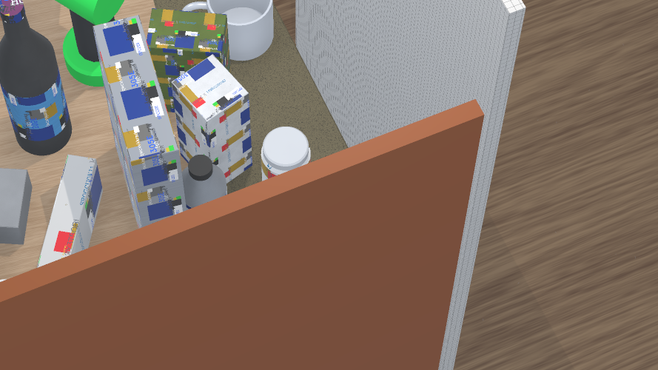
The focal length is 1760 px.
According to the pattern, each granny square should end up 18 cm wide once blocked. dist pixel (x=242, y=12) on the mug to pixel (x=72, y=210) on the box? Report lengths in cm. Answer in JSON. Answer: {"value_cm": 42}
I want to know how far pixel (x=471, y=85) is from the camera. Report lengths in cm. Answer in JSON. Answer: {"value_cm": 212}
